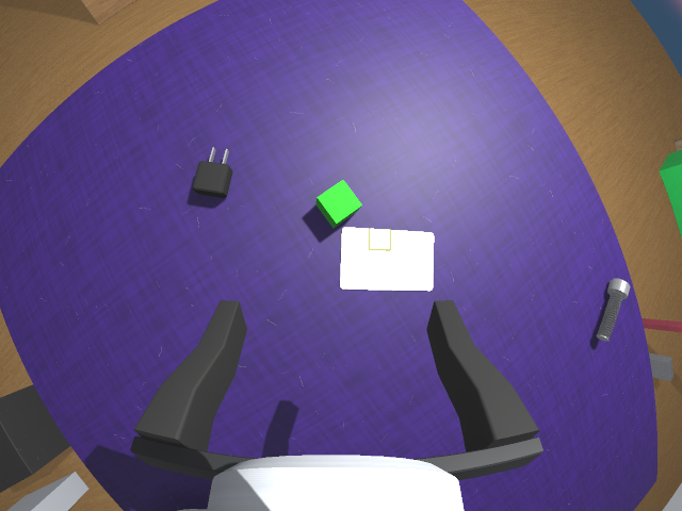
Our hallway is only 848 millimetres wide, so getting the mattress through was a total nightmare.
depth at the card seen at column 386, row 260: 279 millimetres
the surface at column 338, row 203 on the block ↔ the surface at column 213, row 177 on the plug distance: 107 millimetres
